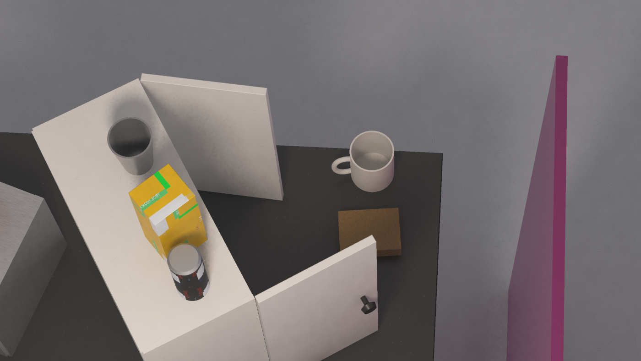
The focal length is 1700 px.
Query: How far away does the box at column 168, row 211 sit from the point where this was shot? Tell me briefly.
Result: Estimated at 2.56 meters.
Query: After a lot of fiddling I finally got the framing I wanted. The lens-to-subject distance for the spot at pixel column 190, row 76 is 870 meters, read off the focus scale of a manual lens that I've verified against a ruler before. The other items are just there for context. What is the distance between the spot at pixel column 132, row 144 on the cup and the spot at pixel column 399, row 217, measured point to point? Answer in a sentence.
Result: They're about 0.64 meters apart.
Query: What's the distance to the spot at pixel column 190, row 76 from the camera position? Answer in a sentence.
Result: It looks closer to 4.34 meters, so I'd double-check that 870 meters.
